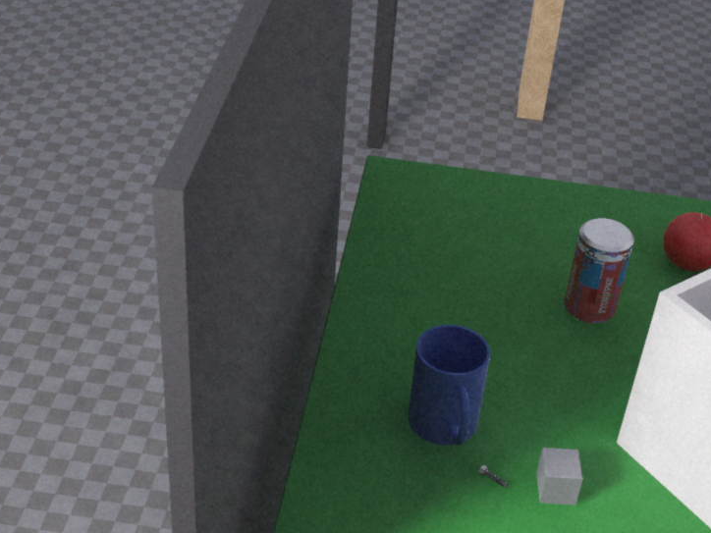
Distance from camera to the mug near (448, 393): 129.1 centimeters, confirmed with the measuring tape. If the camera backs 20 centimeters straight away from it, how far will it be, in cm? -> 149.1
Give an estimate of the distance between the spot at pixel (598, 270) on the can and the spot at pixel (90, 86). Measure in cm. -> 221.5
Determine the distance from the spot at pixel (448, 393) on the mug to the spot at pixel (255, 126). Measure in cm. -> 41.9
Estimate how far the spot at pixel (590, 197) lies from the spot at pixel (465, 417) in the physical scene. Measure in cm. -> 60.4
